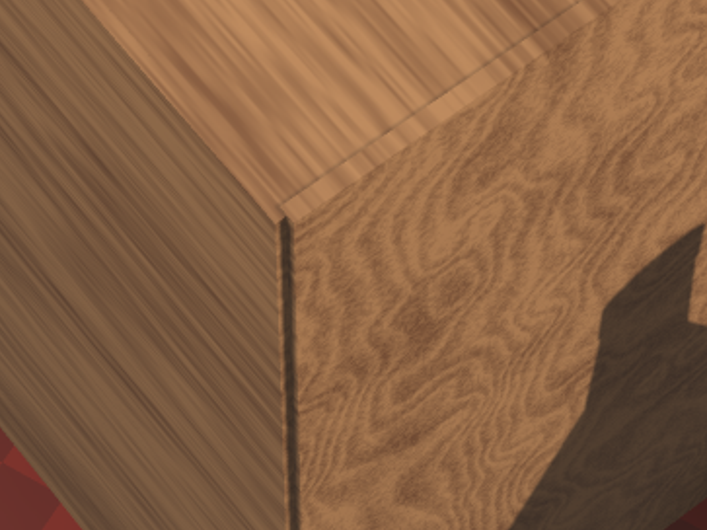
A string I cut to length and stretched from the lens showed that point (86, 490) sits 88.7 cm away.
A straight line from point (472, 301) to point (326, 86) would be 8.9 cm long.
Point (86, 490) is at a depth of 88.7 cm.
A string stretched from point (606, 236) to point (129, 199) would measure 10.4 cm.
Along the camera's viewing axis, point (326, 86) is 62.3 cm out.
